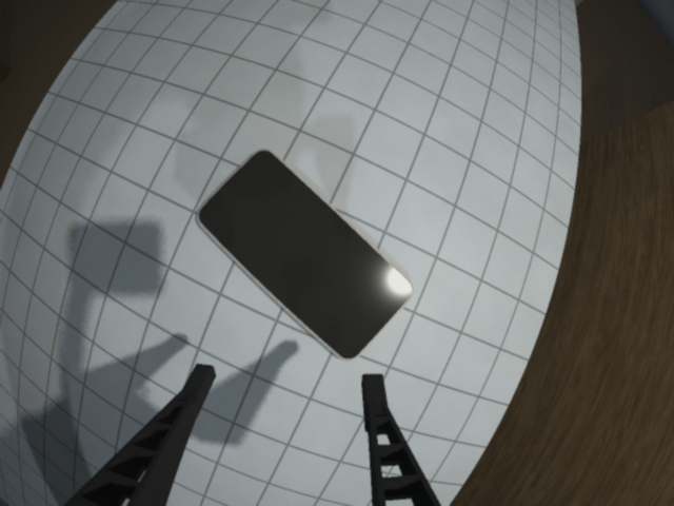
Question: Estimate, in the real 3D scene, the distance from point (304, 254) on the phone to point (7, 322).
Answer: I'd say 29.6 cm.

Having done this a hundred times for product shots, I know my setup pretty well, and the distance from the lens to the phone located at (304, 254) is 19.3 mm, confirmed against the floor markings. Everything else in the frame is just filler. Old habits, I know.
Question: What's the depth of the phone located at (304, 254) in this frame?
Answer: About 19.3 cm, going by the photo. Is 19.3 mm a typo?

